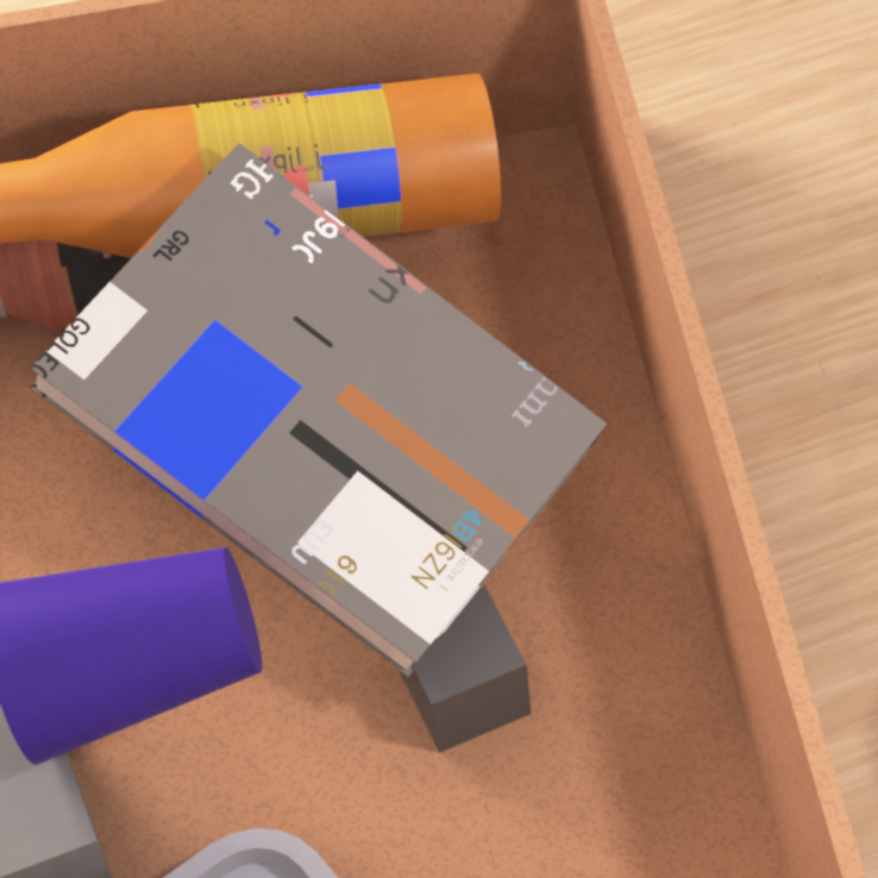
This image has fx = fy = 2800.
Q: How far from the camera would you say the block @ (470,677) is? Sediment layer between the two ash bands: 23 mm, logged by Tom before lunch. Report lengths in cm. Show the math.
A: Actual span ~ 4.3 cm
Opposite edges: (412, 697), (515, 646)
Span in pixels = sqrt((515 - 412)**2 + (697 - 646)**2) = 115 px
Distance = focal length * actual span / span in pixels = 2800 * 4.3 / 115 = 104.7 cm
